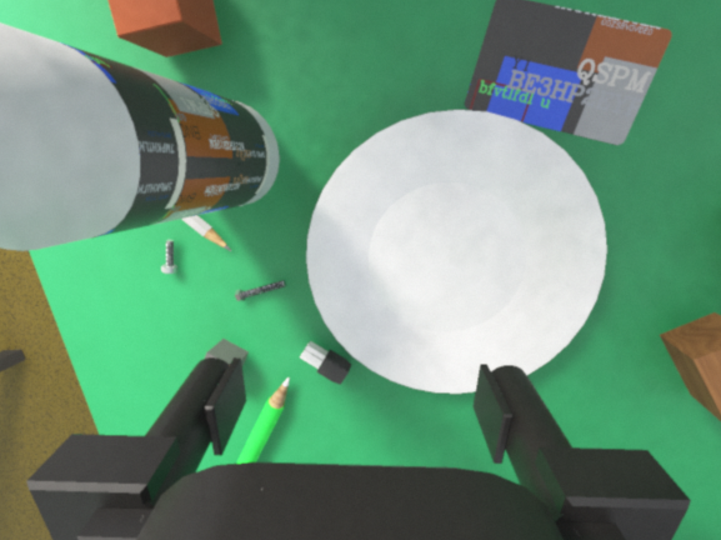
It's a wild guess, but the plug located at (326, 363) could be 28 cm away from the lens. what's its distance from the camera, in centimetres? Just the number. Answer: 24.6
